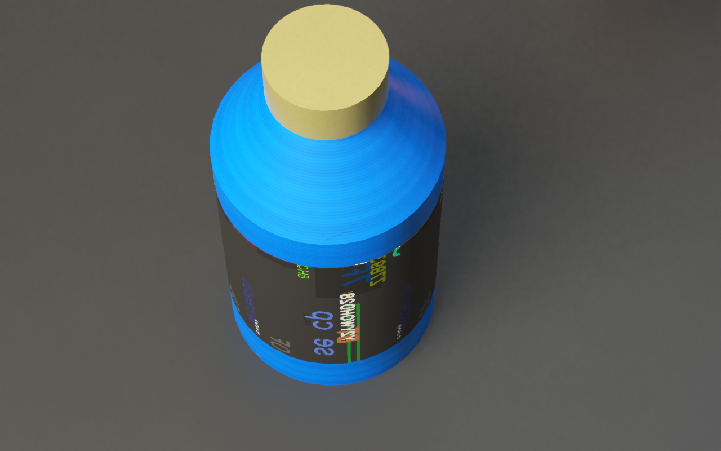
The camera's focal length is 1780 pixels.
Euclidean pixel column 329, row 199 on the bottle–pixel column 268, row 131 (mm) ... 22
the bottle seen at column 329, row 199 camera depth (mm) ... 431
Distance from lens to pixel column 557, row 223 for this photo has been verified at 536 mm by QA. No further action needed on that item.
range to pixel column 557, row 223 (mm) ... 536
